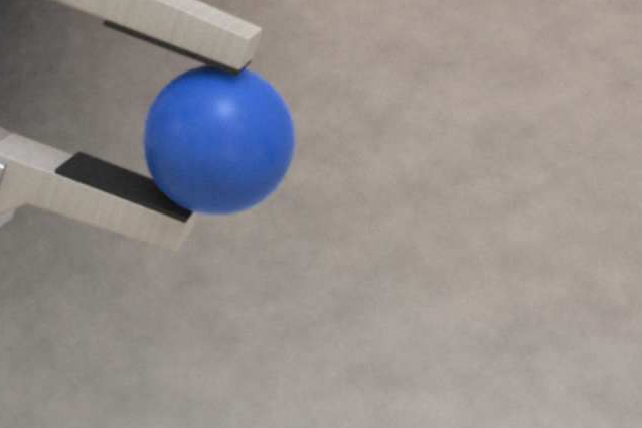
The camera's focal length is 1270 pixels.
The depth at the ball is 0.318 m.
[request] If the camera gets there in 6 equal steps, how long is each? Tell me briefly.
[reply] Going by the figure you gave, it's 0.053 m.
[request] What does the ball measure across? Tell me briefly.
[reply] 0.039 m
